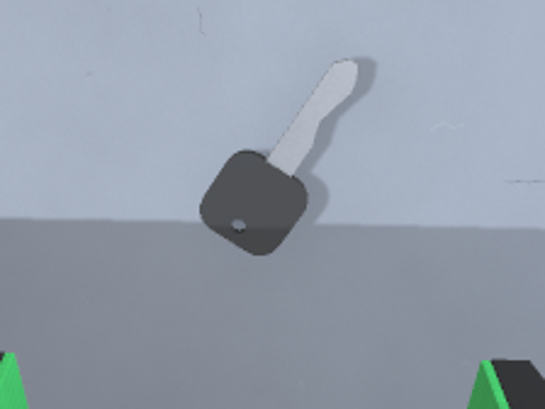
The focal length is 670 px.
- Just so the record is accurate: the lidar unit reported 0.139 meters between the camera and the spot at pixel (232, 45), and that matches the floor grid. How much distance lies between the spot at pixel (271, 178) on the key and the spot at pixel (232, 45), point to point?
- As the crow flies, the spot at pixel (271, 178) on the key to the spot at pixel (232, 45) is 0.029 meters.
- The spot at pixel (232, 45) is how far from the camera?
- In camera coordinates, the spot at pixel (232, 45) has a depth of 0.139 meters.
